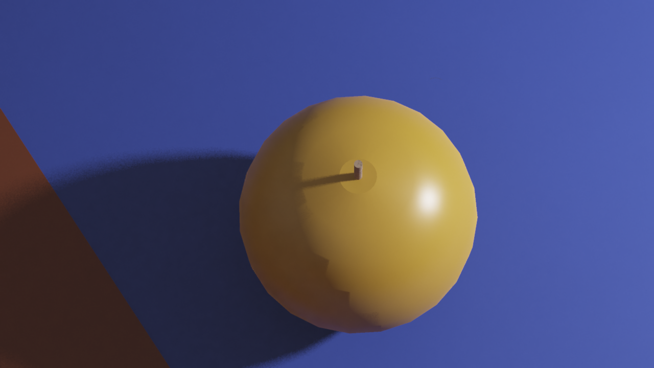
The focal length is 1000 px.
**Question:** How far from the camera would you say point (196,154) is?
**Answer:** 15.4 inches

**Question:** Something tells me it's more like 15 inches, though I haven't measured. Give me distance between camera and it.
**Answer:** 15.4 inches

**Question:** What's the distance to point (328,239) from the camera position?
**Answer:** 12 inches

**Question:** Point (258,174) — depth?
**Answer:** 12.7 inches

